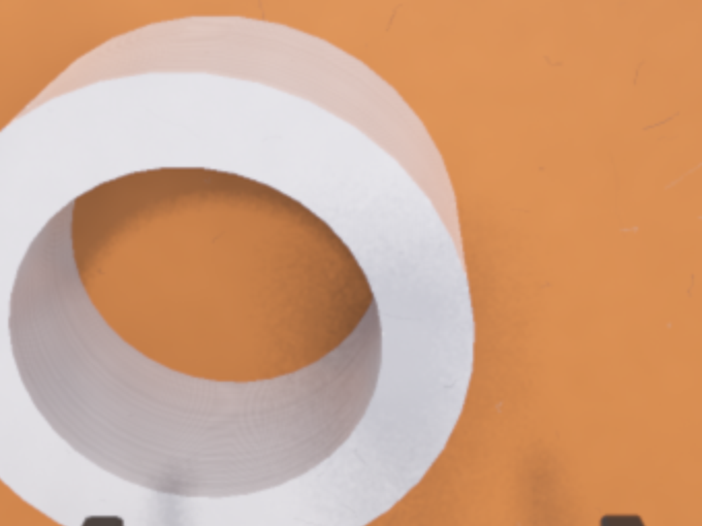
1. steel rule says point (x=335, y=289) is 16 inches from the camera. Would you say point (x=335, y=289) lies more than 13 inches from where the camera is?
yes
